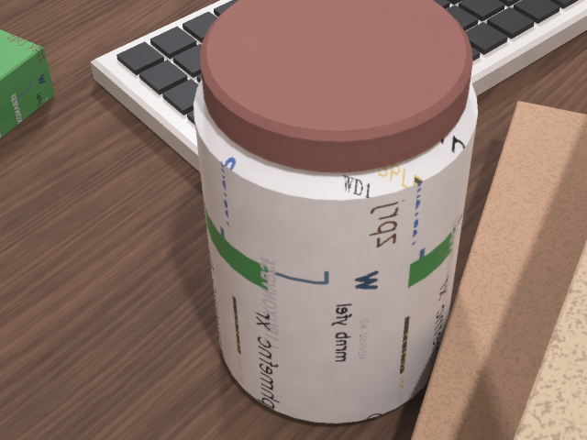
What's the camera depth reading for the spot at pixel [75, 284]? 40.8 cm
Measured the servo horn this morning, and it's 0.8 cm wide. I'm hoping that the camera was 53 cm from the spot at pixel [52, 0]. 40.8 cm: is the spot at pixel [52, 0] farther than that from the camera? yep
